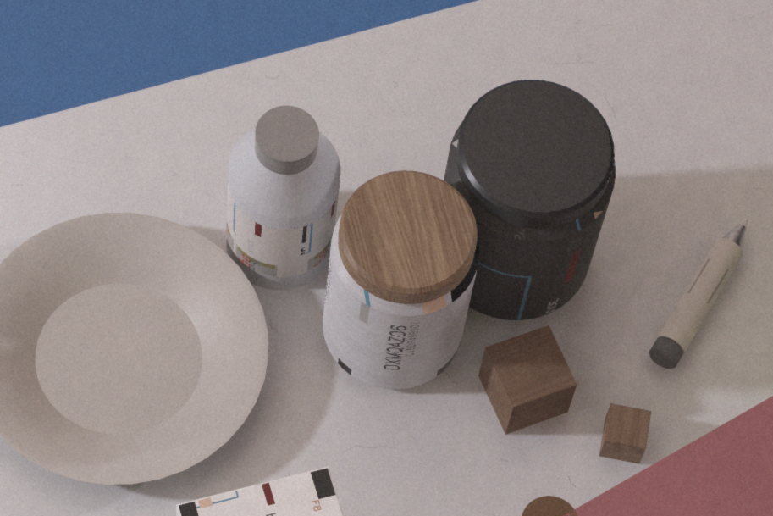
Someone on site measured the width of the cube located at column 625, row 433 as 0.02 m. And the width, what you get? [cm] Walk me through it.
Physical size = 2.0 cm (as stated)
So the width is 2.0 cm.
